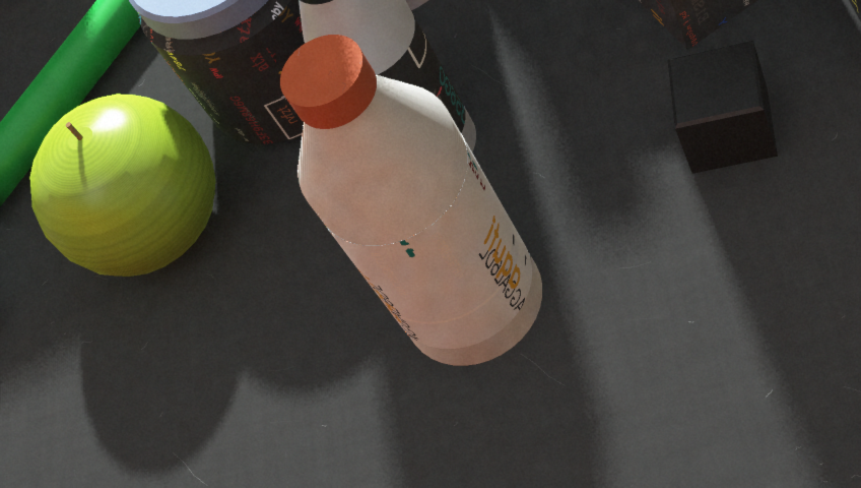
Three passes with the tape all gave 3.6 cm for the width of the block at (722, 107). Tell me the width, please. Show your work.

True size ~ 3.6 cm (your figure)
No estimate is needed, so the answer is 3.6 cm.
